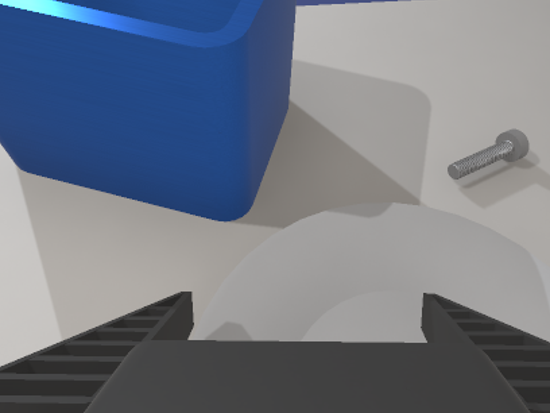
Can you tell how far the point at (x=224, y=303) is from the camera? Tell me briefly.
About 156 millimeters.
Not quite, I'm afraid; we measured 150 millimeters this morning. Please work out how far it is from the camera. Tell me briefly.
The depth is 150 millimeters.
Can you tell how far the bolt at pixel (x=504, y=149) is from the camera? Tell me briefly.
The camera is 201 millimeters from the bolt at pixel (x=504, y=149).
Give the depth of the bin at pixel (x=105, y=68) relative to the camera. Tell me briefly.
The camera is 132 millimeters from the bin at pixel (x=105, y=68).
